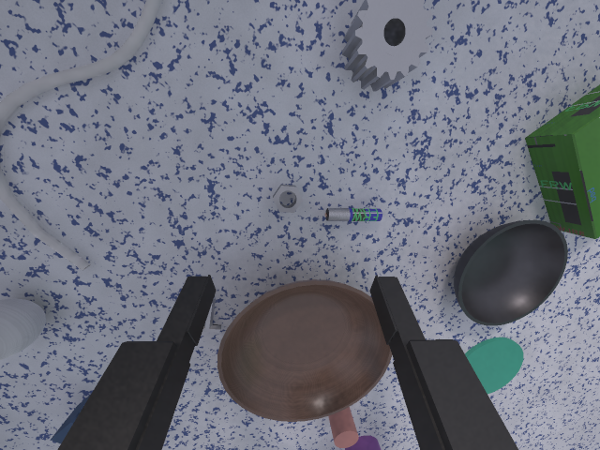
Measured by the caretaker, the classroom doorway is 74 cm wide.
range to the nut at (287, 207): 16 cm
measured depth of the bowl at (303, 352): 20.7 cm
